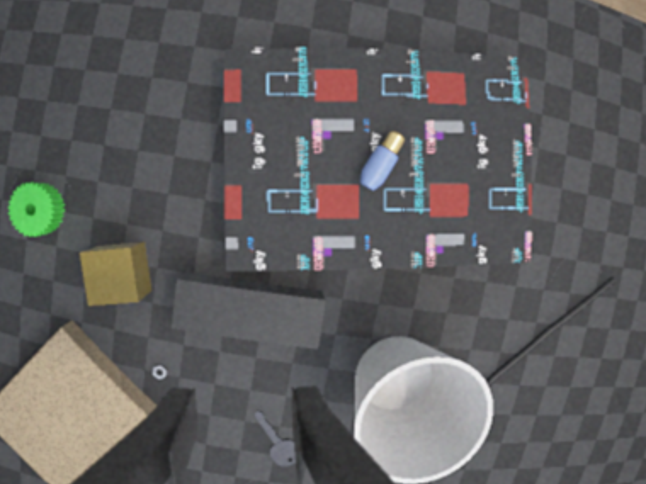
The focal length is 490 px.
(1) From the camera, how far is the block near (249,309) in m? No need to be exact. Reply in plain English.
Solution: The camera is 0.33m from the block near (249,309).
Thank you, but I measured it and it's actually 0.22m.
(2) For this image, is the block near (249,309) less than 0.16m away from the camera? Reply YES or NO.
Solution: NO
